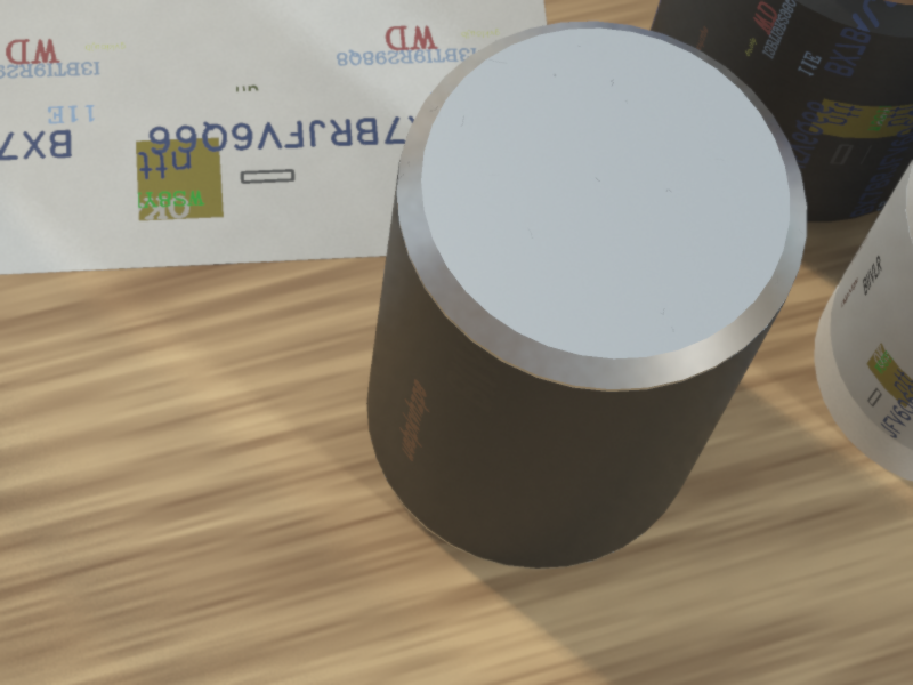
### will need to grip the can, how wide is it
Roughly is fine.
Just about 7cm.

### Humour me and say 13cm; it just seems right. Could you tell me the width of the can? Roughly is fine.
It measures about 7cm.

